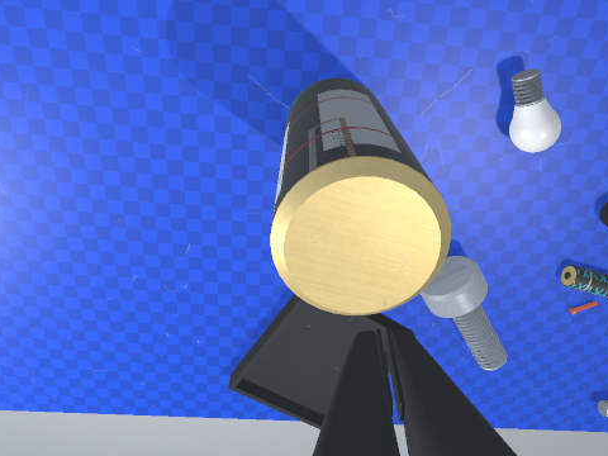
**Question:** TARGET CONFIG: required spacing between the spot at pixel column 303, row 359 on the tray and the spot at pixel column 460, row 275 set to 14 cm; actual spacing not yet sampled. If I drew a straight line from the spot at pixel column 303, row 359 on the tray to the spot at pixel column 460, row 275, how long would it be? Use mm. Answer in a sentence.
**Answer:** I'd say 126 mm.

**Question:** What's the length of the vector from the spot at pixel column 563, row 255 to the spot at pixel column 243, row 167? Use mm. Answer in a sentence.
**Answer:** That's roughly 207 mm.

